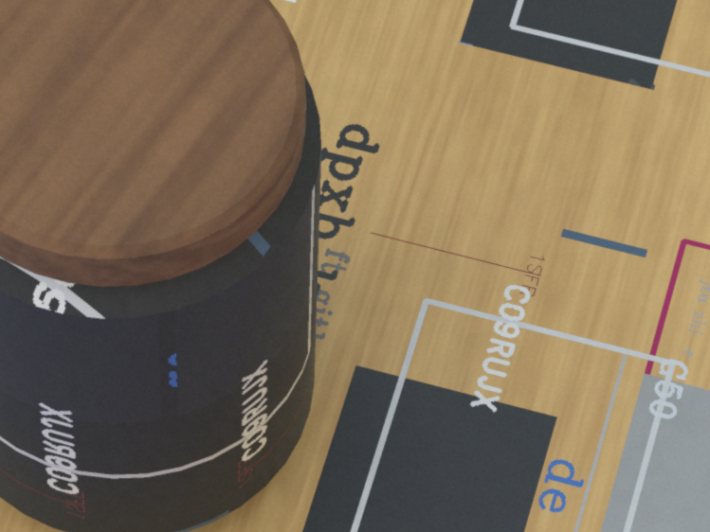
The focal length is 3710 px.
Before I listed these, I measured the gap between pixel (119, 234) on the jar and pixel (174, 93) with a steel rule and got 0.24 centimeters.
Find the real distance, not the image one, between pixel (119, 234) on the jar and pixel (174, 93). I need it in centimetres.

It looks closer to 3.6 centimeters, so I'd double-check that 0.24 centimeters.

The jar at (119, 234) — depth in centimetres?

around 74.4 centimeters

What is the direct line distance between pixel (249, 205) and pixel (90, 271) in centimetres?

around 3.5 centimeters

